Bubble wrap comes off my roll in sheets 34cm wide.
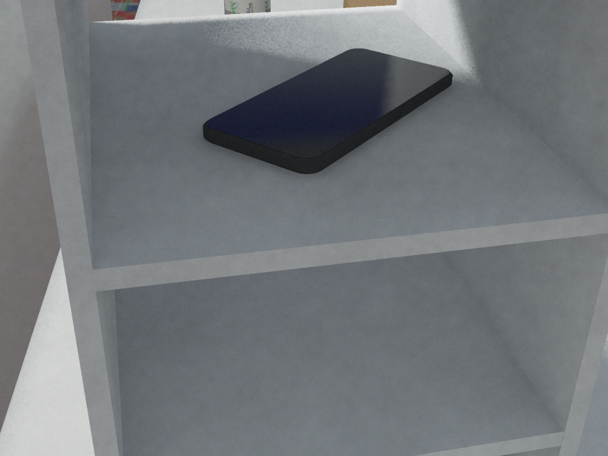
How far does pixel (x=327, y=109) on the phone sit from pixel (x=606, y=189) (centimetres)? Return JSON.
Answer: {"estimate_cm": 14.8}
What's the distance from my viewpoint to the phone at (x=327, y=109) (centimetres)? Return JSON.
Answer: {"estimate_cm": 44.6}
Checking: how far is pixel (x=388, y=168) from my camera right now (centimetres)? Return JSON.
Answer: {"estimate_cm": 40.7}
